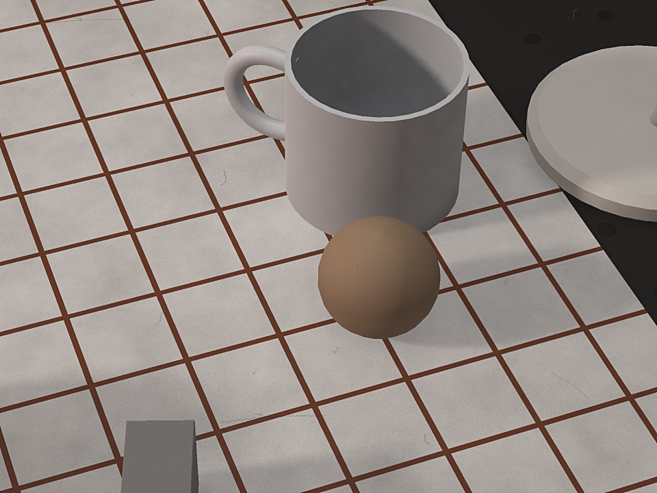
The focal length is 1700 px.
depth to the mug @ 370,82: 0.883 metres
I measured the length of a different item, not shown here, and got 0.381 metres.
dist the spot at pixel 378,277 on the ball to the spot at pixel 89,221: 0.172 metres
